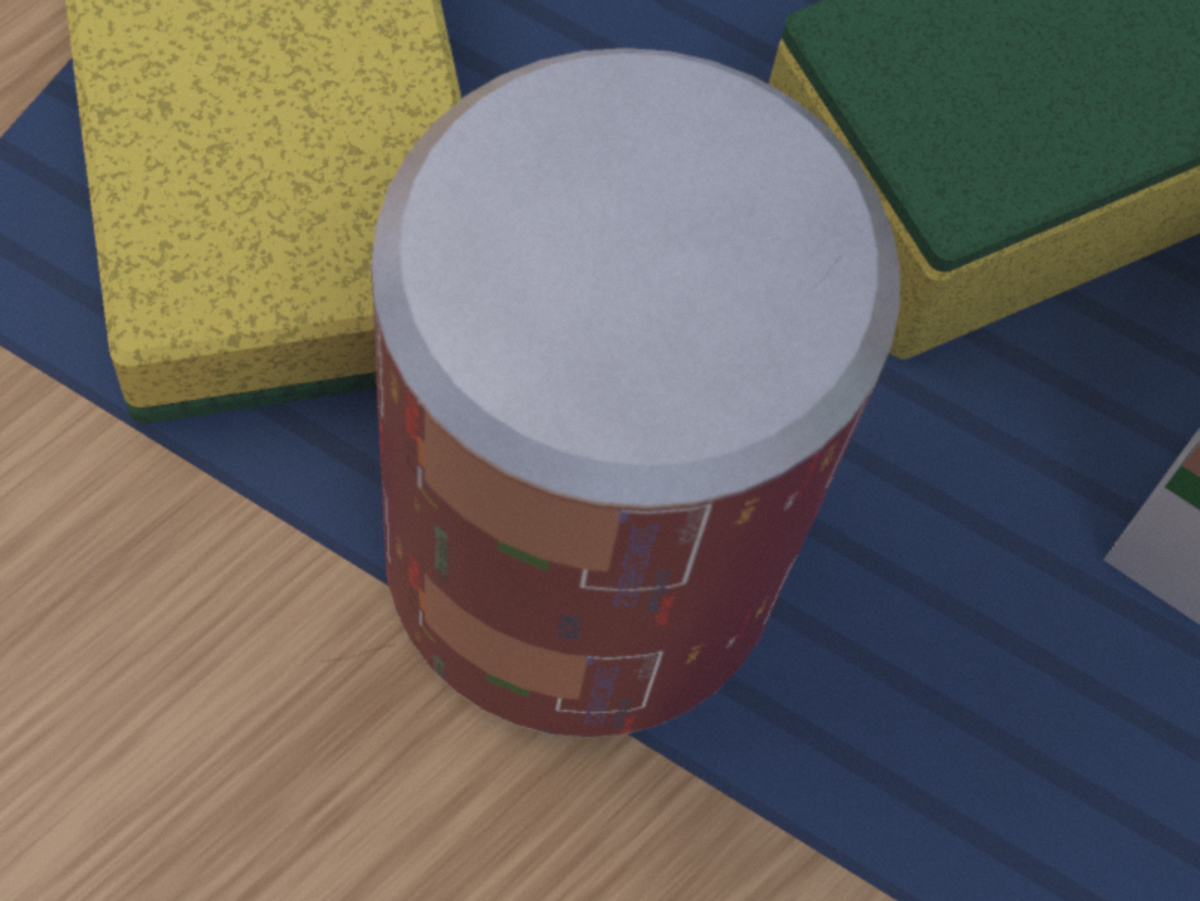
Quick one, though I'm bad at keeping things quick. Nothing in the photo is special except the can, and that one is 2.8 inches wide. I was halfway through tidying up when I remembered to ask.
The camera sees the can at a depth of 10.1 inches.
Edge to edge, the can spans 2.8 inches.
